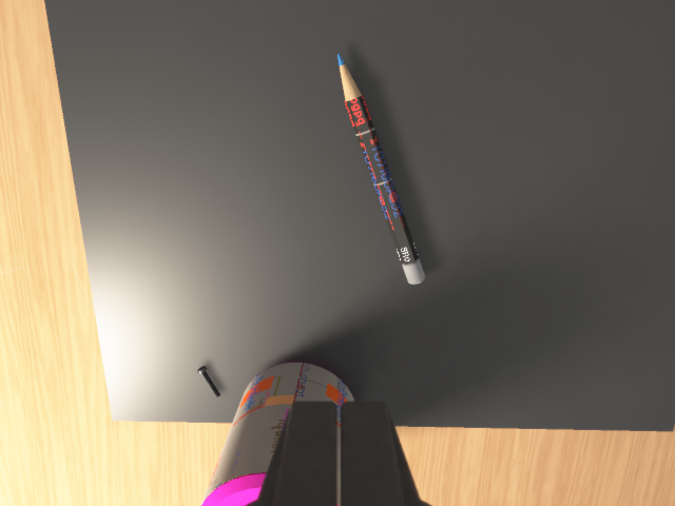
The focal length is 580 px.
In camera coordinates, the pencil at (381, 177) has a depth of 310 mm.
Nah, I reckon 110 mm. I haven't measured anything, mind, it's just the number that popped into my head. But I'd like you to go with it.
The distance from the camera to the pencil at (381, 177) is 310 mm.
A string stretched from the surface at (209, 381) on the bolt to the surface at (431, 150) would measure 196 mm.
